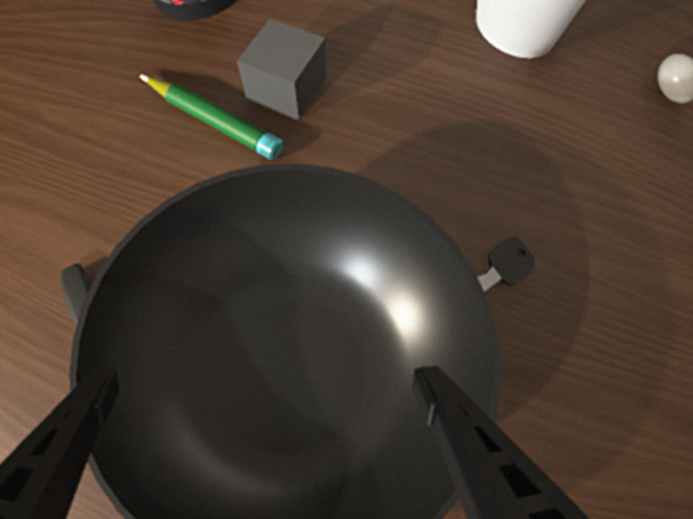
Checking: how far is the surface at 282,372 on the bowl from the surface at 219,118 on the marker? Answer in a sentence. I'd say 5.1 inches.
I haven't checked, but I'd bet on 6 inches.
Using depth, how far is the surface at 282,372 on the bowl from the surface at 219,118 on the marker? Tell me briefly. Close to 5.1 inches.
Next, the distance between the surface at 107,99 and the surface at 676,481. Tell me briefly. Somewhere around 14.7 inches.
